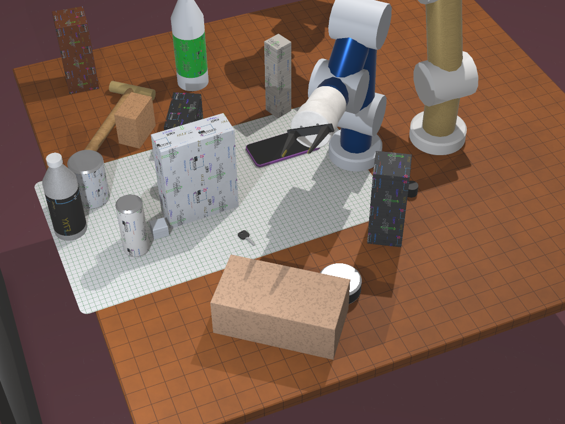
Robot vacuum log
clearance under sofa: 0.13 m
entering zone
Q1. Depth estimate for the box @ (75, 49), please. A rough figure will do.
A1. Roughly 2.2 m

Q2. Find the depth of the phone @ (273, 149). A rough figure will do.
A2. Roughly 2.2 m

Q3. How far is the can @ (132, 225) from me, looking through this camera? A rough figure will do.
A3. Roughly 1.9 m

